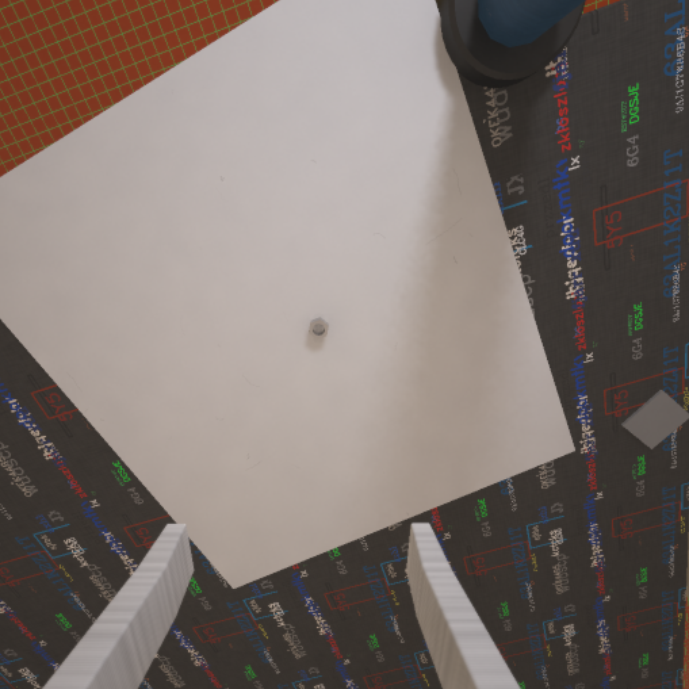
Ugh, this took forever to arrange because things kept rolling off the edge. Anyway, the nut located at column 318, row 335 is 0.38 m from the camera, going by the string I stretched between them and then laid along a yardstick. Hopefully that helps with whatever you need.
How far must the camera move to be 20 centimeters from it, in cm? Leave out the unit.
18

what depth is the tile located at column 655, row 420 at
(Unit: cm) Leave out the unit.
45.1

